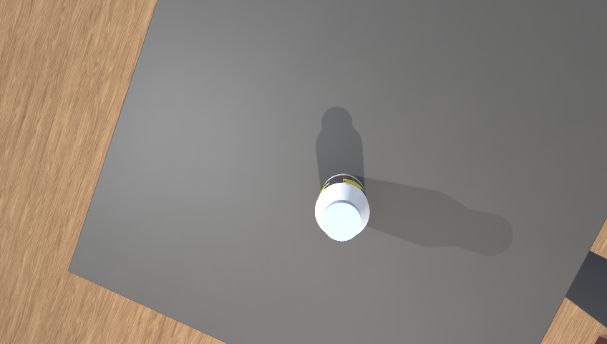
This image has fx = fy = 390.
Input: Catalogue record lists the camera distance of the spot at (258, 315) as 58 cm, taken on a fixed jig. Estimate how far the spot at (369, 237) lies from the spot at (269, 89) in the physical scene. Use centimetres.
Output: 25.3 cm
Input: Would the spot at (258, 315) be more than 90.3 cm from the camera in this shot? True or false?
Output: false
